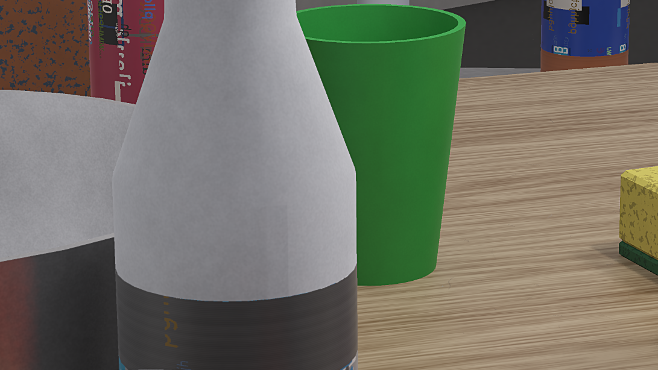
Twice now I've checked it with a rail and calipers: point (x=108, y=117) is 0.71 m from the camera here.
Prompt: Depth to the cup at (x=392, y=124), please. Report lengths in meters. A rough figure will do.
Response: 0.86 m

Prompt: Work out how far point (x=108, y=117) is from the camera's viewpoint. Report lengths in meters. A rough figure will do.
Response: 0.71 m

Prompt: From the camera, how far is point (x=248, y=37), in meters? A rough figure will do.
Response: 0.51 m

